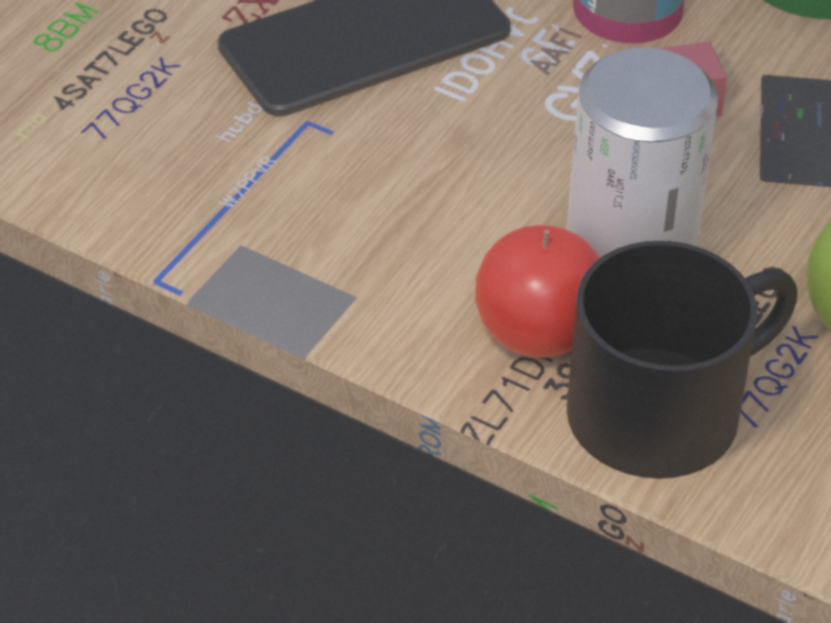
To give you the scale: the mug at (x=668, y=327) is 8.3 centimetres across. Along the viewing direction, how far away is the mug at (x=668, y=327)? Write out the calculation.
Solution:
Real size = 8.3 cm (from the question)
Endpoints: (573, 334), (745, 384)
Size in pixels = √((745 - 573)² + (384 - 334)²) = 179 px
Focal length ≈ 2490 px
Distance from the camera = focal length · real size / size in pixels = 2490 · 8.3 / 179 = 115.5 cm
